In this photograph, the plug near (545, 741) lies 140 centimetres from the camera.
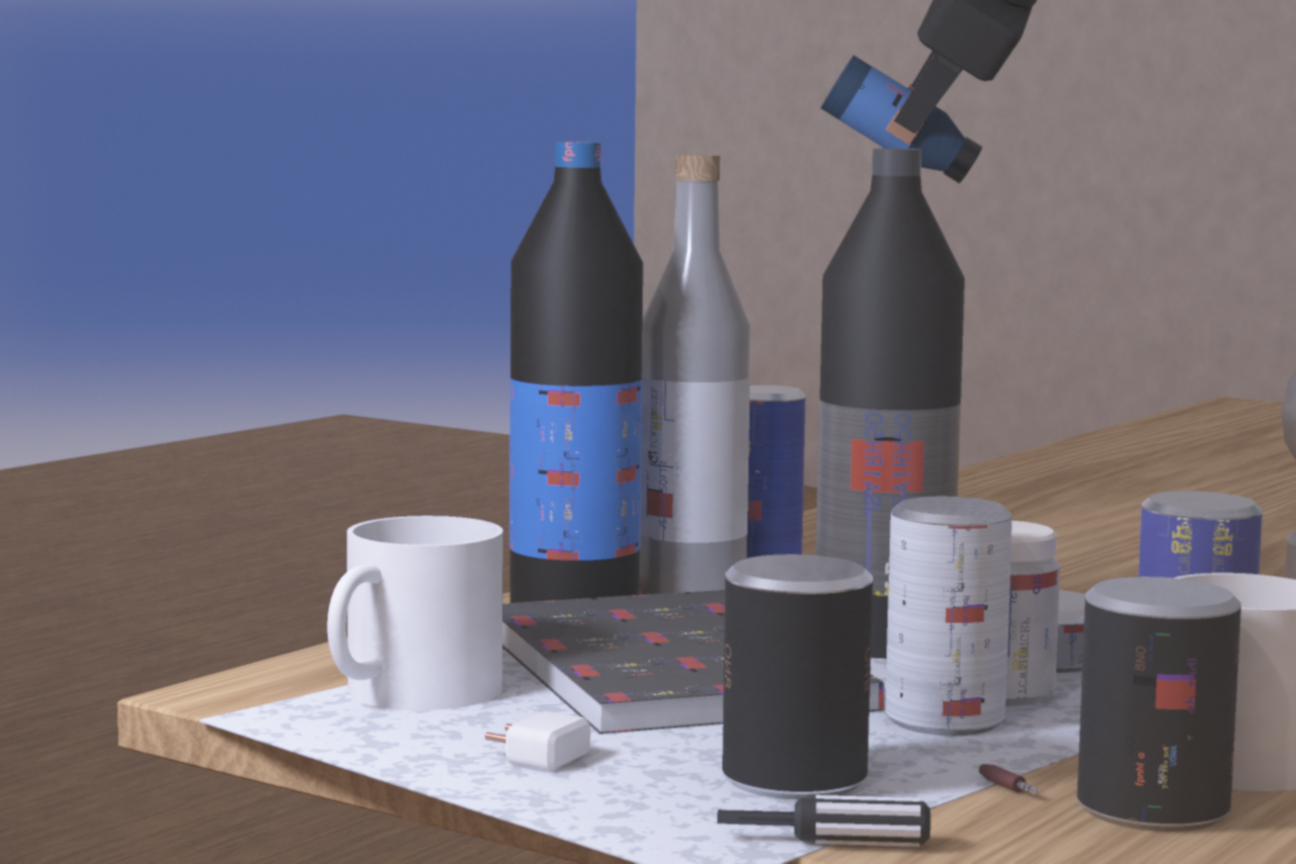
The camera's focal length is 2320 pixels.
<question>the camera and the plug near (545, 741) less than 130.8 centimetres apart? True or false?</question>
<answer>false</answer>
